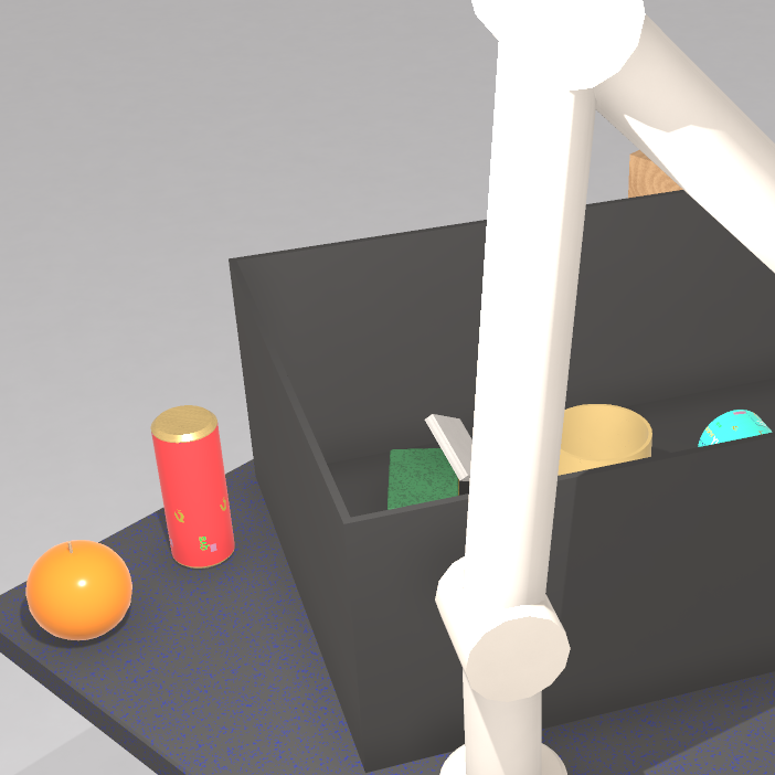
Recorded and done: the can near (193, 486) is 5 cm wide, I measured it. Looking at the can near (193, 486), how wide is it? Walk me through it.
True span = 5.0 cm (from the question)
No estimate is needed, so the answer is 5.0 cm.
